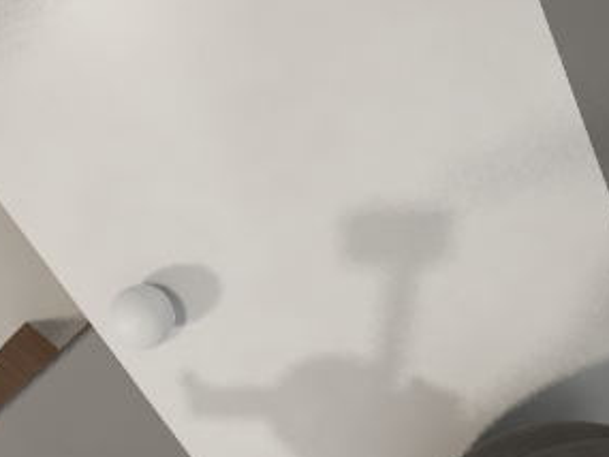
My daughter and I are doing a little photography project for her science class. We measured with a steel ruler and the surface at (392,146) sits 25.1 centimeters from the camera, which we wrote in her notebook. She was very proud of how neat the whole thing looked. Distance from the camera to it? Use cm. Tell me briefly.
Based on your figure, 25.1 centimeters.
